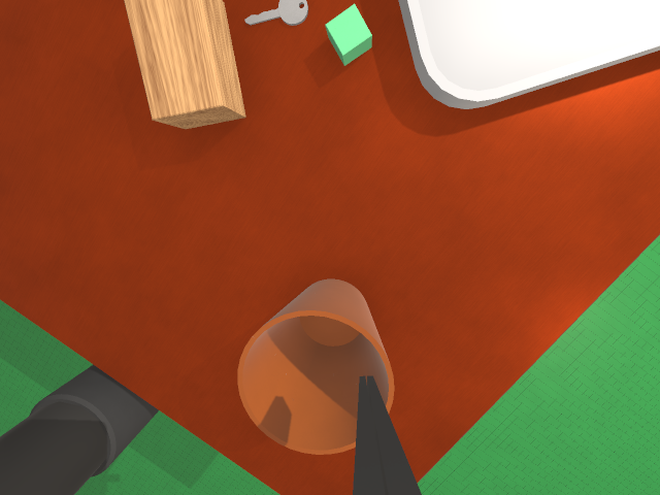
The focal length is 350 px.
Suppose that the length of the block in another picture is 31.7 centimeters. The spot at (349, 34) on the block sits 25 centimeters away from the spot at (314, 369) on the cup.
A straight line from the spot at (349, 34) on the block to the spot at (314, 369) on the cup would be 25 centimeters long.
